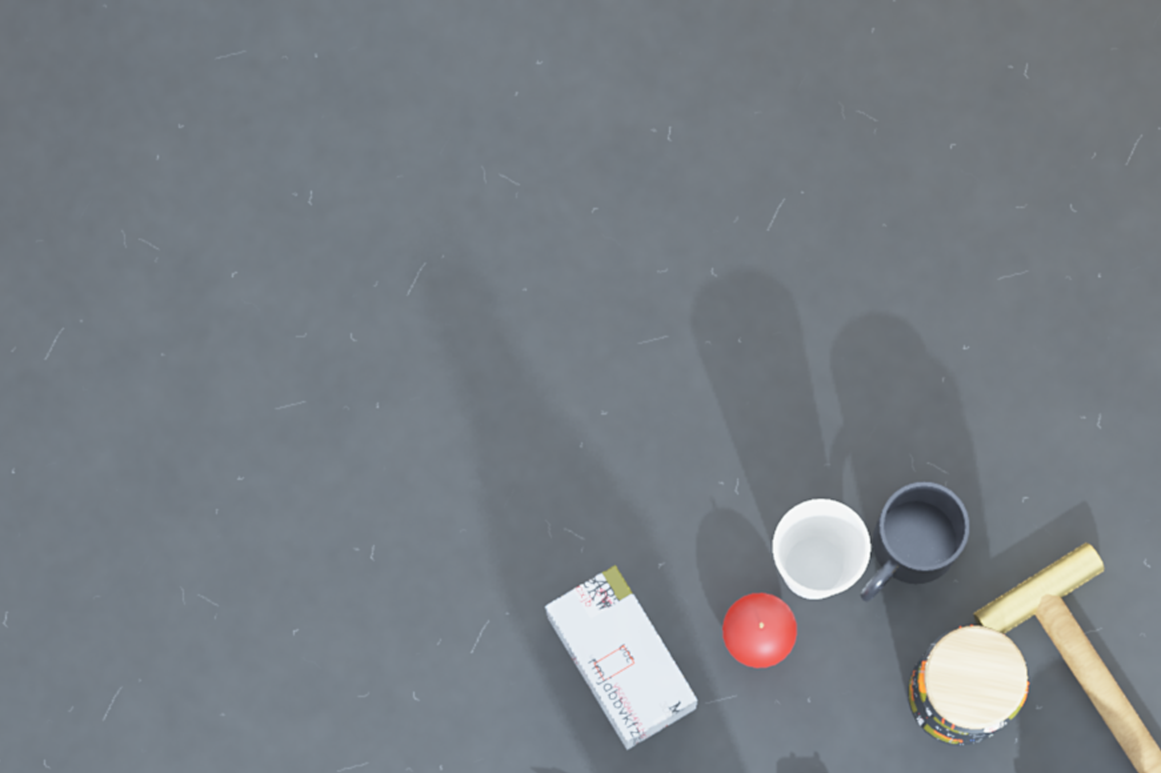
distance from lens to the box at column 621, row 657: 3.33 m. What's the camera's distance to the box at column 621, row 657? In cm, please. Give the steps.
Depth = 333.0 cm (from the question)
There's nothing to calculate: the depth is 333.0 cm.
